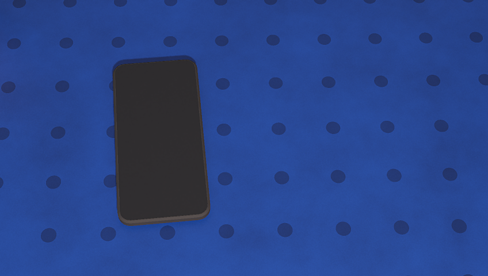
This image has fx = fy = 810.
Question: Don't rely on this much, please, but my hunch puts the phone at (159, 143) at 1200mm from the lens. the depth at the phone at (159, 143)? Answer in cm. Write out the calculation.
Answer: Physical span ≈ 7.0 cm
Endpoints: (115, 146), (203, 138)
Span in pixels = √((203 - 115)² + (146 - 138)²) = 88 px
Depth = focal length · physical span / span in pixels = 810 · 7.0 / 88 = 64.4 cm
